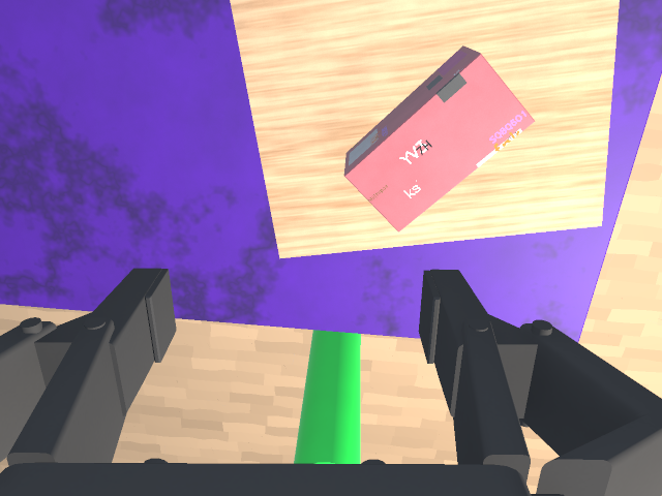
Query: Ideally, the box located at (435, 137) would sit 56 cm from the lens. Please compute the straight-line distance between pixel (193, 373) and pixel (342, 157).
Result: 122 cm
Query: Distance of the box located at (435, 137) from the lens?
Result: 43.3 cm
